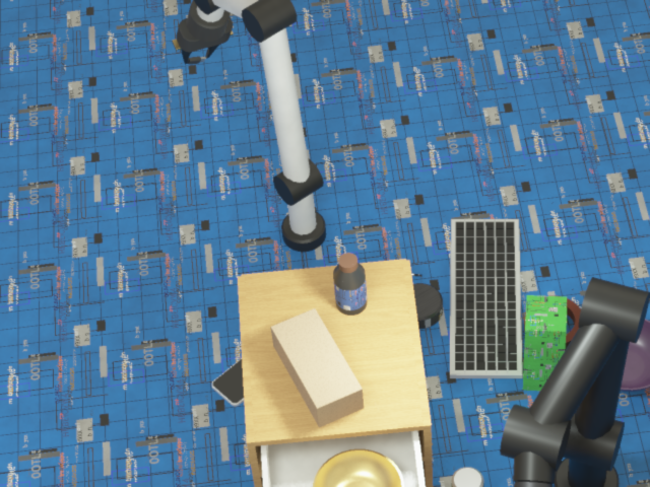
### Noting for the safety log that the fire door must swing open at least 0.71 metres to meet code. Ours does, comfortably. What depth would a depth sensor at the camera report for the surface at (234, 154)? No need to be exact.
3.6 metres

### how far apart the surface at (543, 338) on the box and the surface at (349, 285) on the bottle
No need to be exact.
0.4 metres

